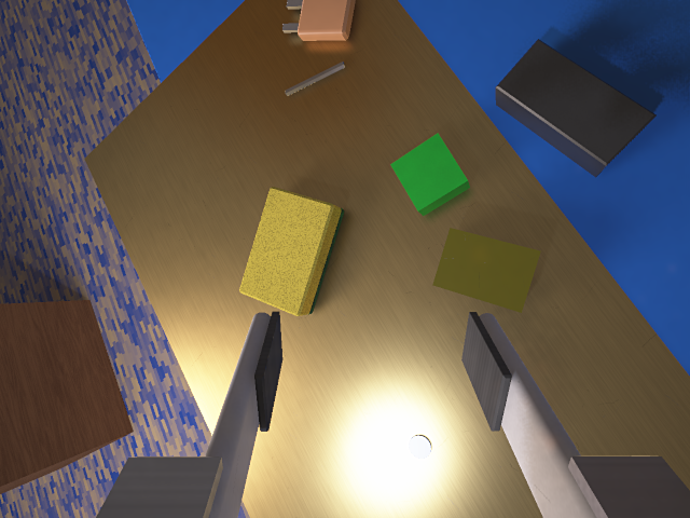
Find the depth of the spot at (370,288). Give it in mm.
Its depth is about 351 mm.
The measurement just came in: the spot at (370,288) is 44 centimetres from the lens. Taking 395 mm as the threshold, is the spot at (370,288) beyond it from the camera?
Yep
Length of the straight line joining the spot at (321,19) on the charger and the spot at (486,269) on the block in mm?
326 mm
